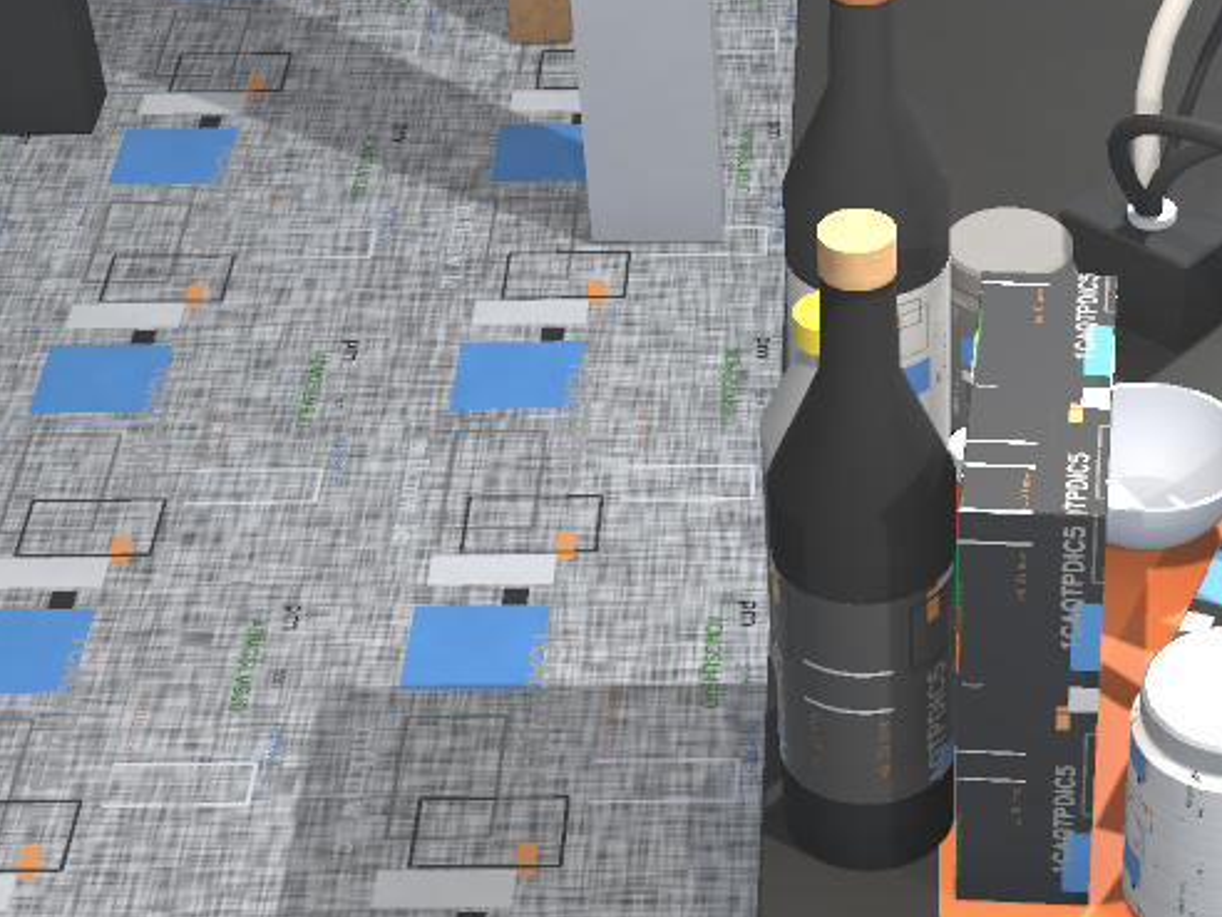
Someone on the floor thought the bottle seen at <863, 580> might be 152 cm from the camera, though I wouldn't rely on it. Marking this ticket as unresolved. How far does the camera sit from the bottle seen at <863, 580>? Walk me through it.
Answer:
Real size ~ 7.4 cm
Edge pixels: (771, 540), (954, 540)
Apparent size = 954 - 771 = 183 px
Focal length ~ 3050 px
Distance from the camera = focal length * real size / apparent size = 3050 * 7.4 / 183 = 123.3 cm
